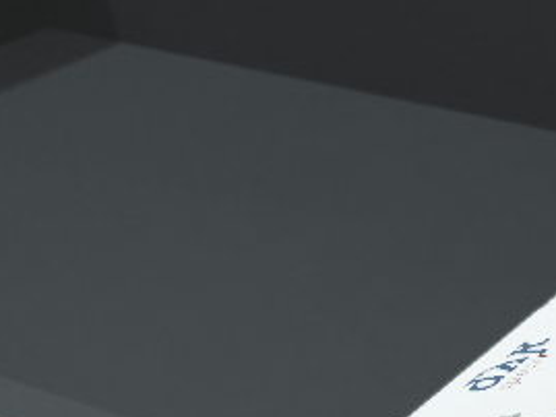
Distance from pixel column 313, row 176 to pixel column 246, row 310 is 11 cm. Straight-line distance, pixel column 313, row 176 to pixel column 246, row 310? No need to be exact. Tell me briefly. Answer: Based on your figure, 11 cm.
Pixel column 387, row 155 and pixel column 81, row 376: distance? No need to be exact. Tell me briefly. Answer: Straight line: 19 cm.
